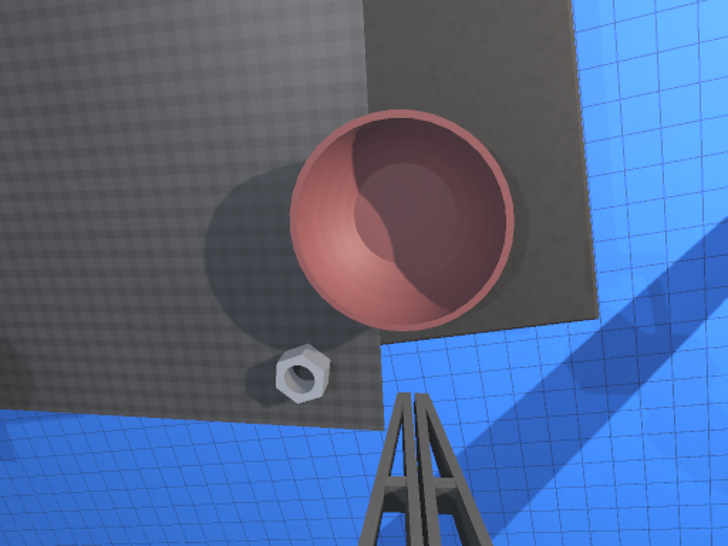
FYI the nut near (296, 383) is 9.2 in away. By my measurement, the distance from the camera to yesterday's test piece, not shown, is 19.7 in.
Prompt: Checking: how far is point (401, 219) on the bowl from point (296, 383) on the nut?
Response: 3.8 in

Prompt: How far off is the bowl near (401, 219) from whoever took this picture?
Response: 8 in

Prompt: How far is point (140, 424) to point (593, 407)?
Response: 34.6 in

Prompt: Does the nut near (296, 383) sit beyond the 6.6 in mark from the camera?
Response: yes

